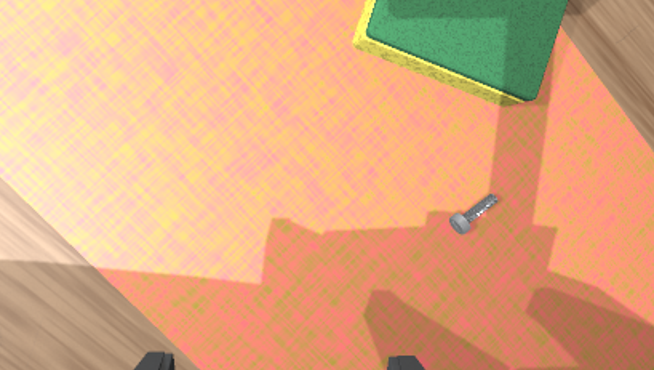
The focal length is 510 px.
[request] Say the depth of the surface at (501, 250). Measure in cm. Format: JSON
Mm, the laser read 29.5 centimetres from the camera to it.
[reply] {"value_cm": 29.5}
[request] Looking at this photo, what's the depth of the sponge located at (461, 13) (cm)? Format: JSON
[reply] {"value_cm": 25.7}
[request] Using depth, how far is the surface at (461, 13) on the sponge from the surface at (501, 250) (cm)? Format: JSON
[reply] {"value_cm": 12.8}
